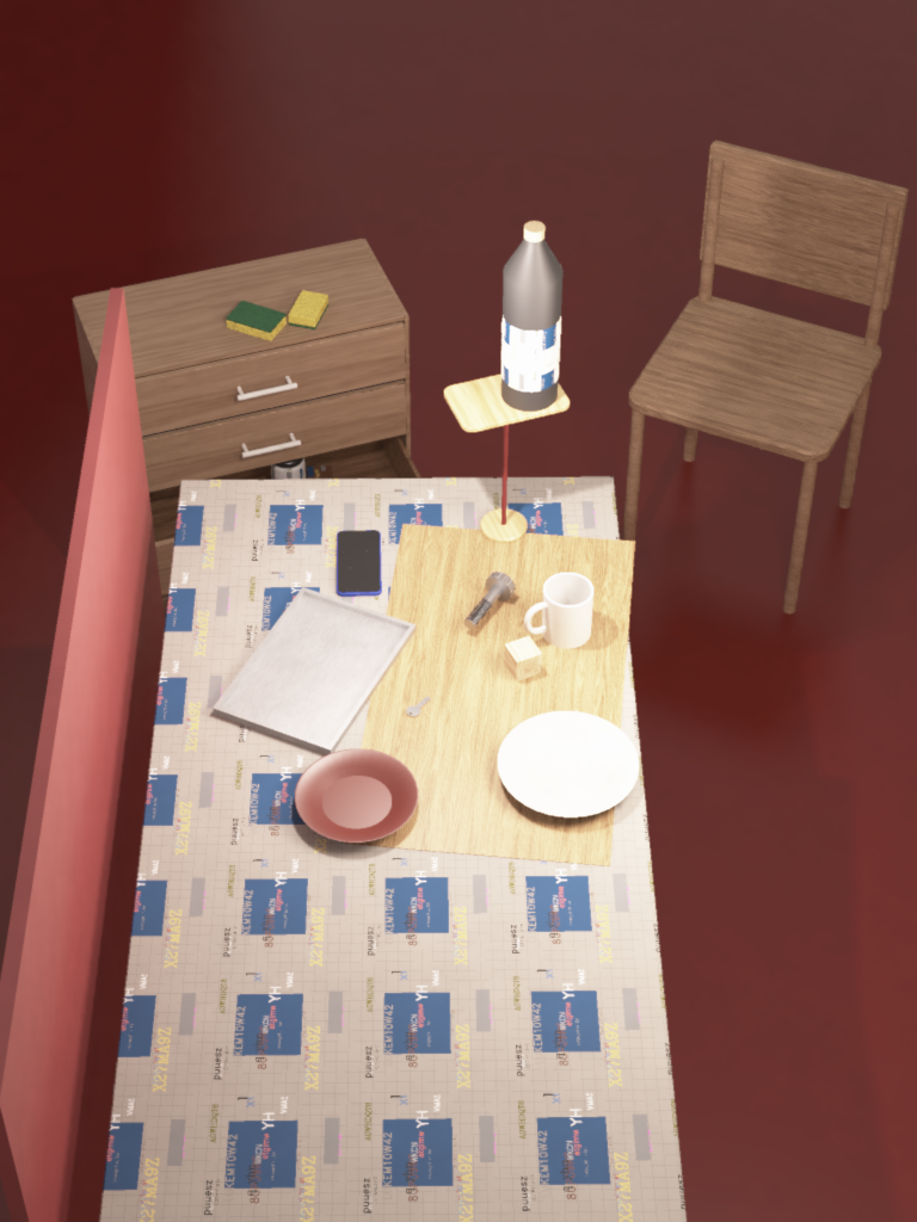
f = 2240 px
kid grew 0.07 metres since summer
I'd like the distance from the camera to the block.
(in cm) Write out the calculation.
True span ≈ 5.5 cm
Edge pixels: (505, 664), (539, 653)
Apparent span = √((539 - 505)² + (664 - 653)²) = 36 px
Distance = focal length · true span / apparent span = 2240 · 5.5 / 36 = 342.2 cm
